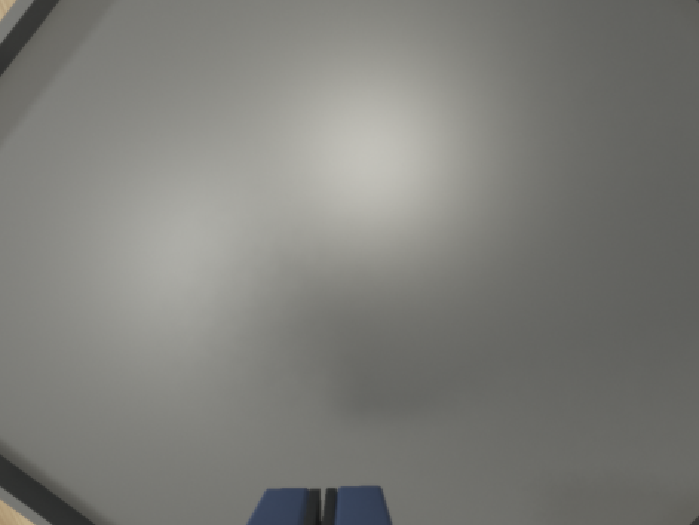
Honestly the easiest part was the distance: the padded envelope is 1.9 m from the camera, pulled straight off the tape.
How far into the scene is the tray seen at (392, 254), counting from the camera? 0.163 m
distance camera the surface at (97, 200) 0.162 m
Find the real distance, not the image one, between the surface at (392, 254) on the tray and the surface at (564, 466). 0.068 m
